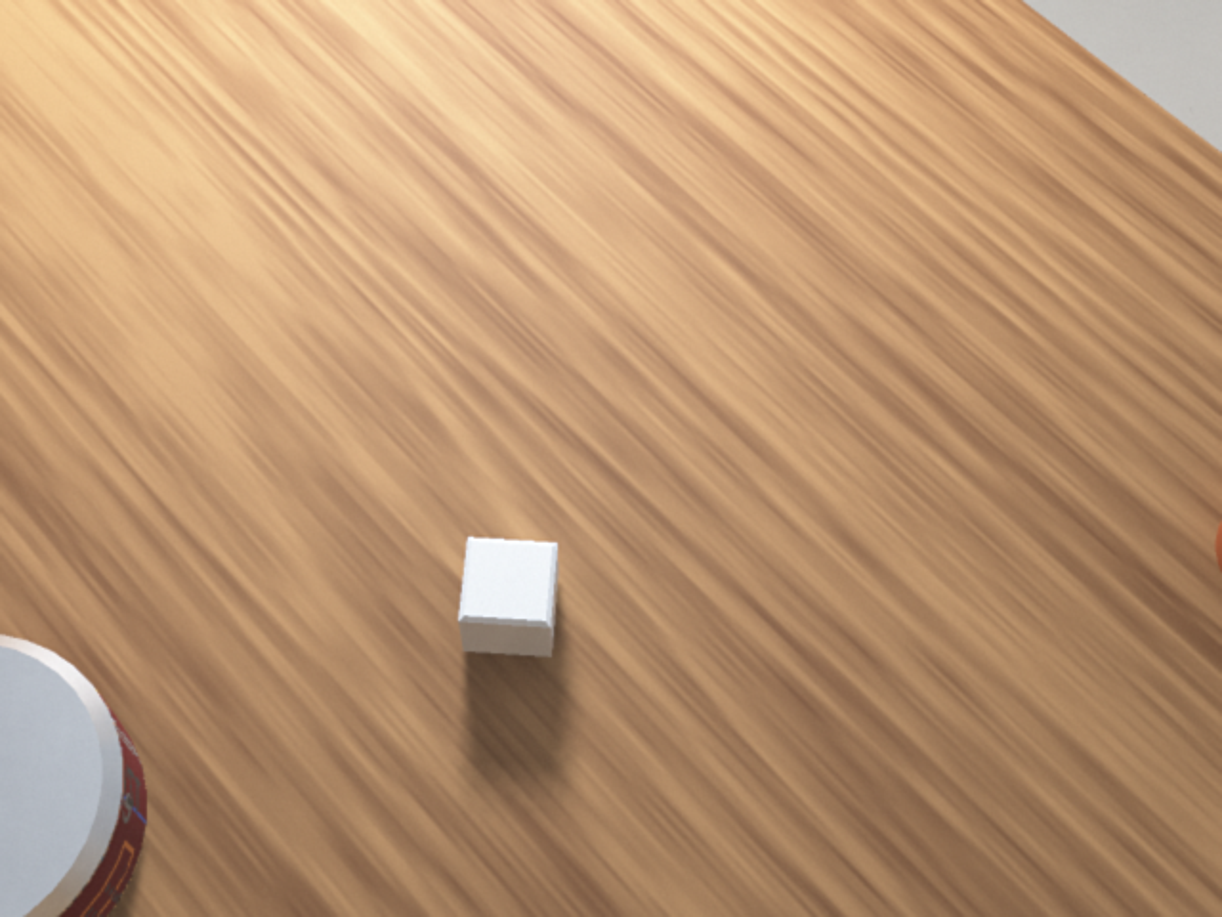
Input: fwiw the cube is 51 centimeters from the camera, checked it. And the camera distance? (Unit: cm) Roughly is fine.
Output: Depth: 51 centimeters.
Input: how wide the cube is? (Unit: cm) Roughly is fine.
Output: 3 centimeters
